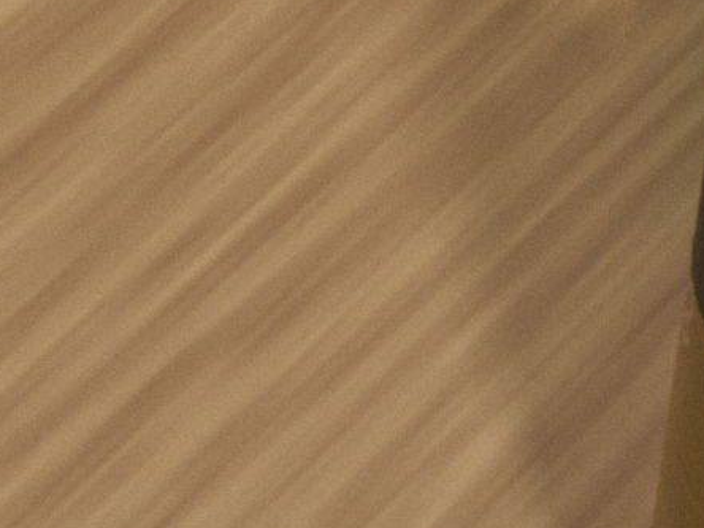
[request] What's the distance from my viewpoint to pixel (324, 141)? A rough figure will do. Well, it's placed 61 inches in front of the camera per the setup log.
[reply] 61 inches
